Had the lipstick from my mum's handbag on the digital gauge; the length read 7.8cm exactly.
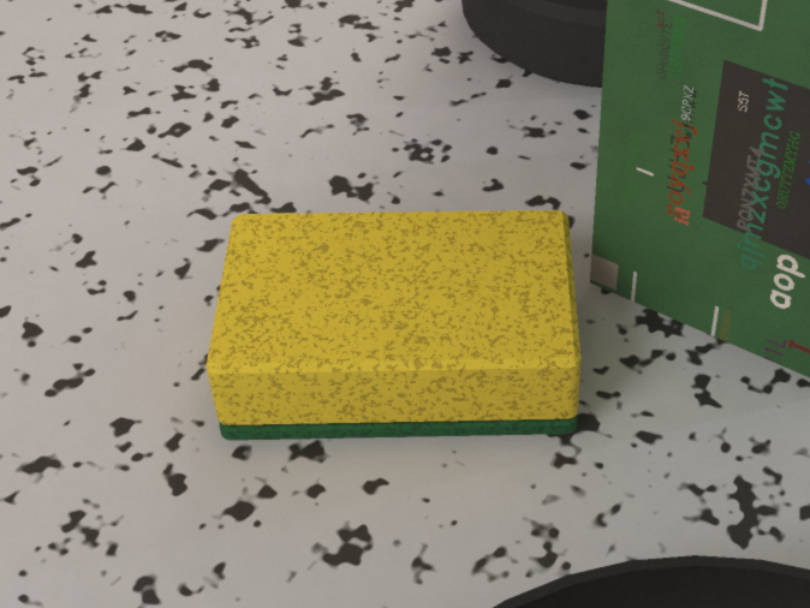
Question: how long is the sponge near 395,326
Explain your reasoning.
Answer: Distance from the camera: about 40.4 cm
Edges: (213, 327), (577, 320)
Size in the image = sqrt((577 - 213)^2 + (327 - 320)^2) = 364 px
Focal length: about 1370 px
Physical size = distance from the camera * size in the image / focal length = 40.4 * 364 / 1370 = 10.7 cm
